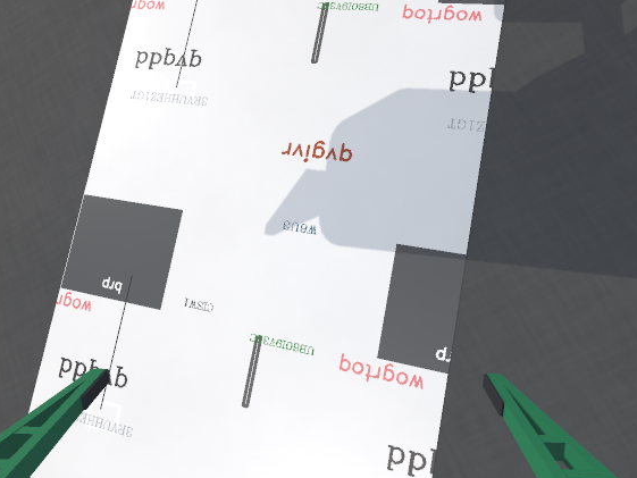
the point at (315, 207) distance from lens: 23.6 cm
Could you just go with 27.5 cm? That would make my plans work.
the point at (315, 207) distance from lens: 23.6 cm
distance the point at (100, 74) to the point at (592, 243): 27.7 cm
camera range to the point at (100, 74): 27.9 cm
